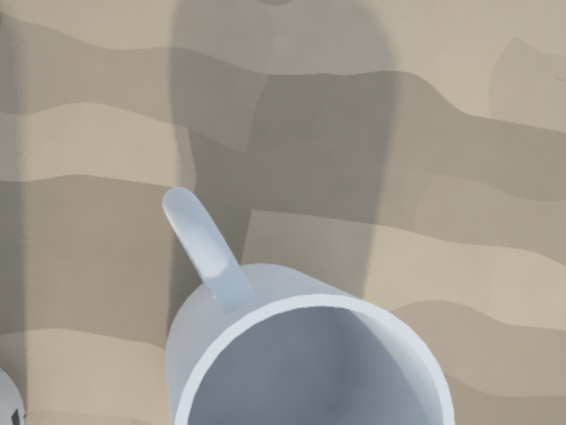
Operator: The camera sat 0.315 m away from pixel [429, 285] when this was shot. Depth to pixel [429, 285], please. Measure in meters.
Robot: 0.315 m
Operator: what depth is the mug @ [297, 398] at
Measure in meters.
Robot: Roughly 0.302 m
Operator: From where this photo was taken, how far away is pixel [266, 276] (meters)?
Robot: Roughly 0.252 m
